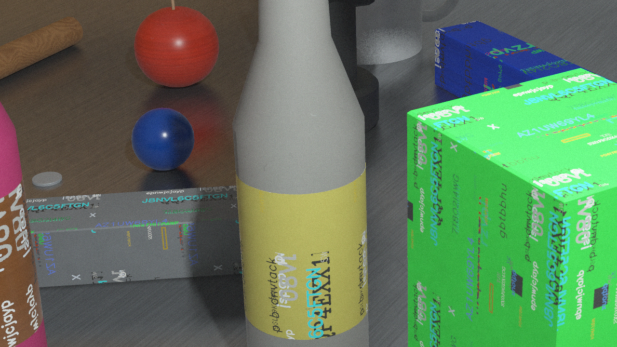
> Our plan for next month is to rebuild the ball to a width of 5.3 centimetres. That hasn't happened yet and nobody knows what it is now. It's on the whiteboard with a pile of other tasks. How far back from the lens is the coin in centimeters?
Roughly 84 centimetres from the viewpoint.
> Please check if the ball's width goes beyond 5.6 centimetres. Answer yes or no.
No.
